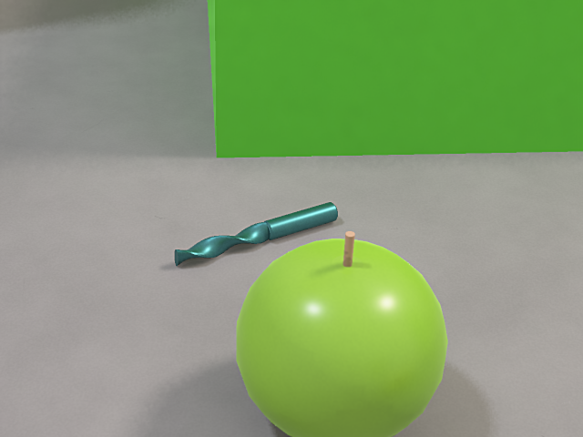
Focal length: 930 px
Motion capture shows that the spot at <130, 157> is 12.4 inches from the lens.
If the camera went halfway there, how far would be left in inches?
6.2 inches.
